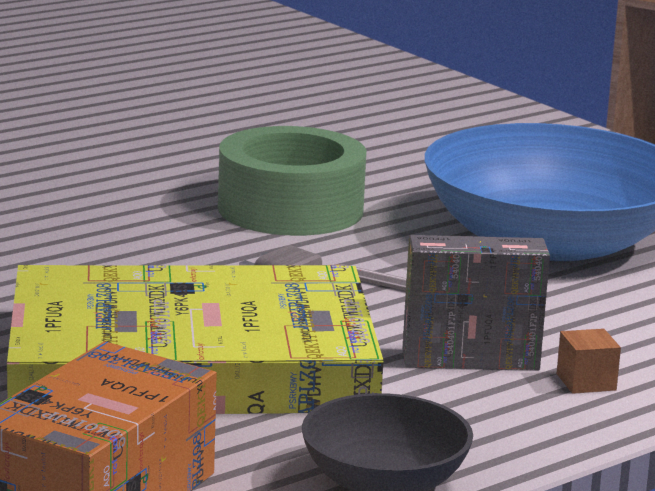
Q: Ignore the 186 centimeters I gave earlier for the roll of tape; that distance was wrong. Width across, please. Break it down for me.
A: Distance from the camera ~ 150.4 cm
Edge pixels: (219, 179), (364, 182)
Size in the image = sqrt((364 - 219)**2 + (182 - 179)**2) = 145 px
Focal length ~ 2050 px
True size = distance from the camera * size in the image / focal length = 150.4 * 145 / 2050 = 10.6 cm
